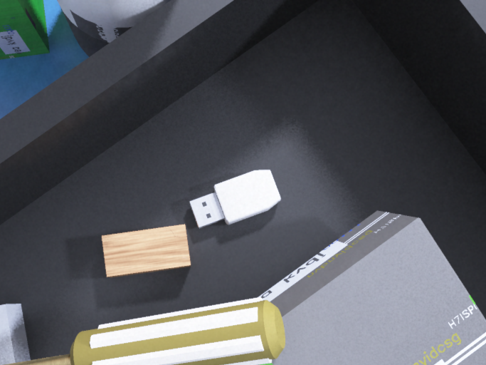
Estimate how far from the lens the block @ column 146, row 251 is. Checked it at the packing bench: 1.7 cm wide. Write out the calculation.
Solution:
True size ≈ 1.7 cm (as stated)
Opposite edges: (143, 230), (148, 271)
Apparent size = sqrt((148 - 143)^2 + (271 - 230)^2) = 41 px
Focal length ≈ 730 px
Depth = focal length * true size / apparent size = 730 * 1.7 / 41 = 30.3 cm
